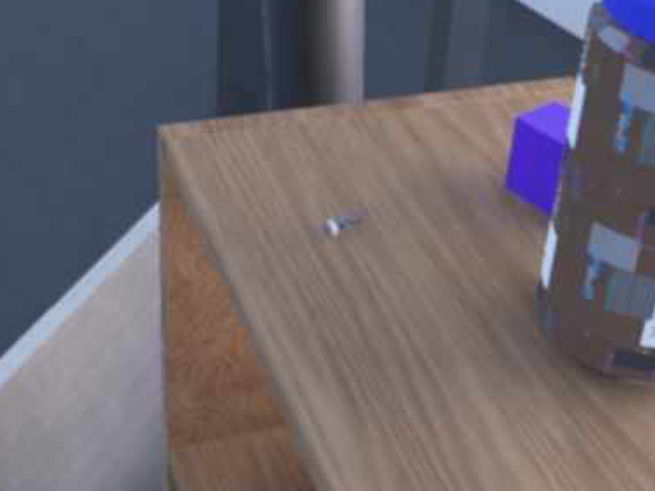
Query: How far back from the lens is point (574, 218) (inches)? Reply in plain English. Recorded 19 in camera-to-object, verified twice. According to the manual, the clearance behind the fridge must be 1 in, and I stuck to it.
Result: The scene depth at point (574, 218) is 19 in.
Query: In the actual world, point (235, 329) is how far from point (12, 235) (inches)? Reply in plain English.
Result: The distance from point (235, 329) to point (12, 235) is 89.3 in.
